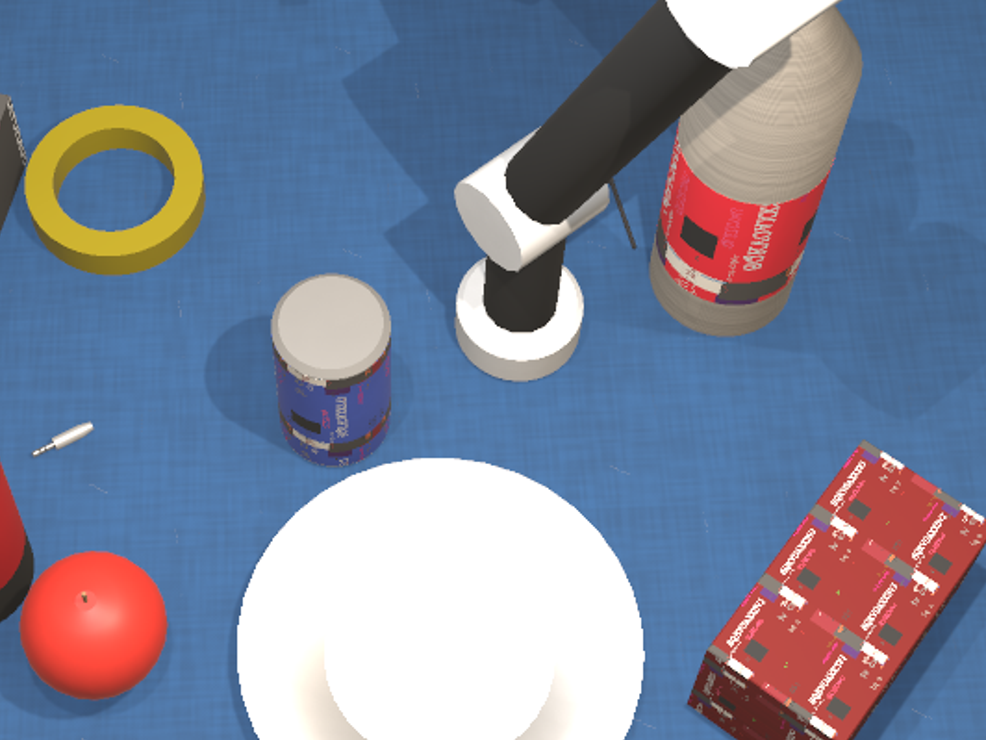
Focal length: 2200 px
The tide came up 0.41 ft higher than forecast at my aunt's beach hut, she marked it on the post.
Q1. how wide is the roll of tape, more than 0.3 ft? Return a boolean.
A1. true

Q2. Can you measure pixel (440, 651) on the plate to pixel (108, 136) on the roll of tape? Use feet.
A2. That's roughly 1.3 ft.

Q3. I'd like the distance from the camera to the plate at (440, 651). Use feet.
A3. Somewhere near 4.1 ft.

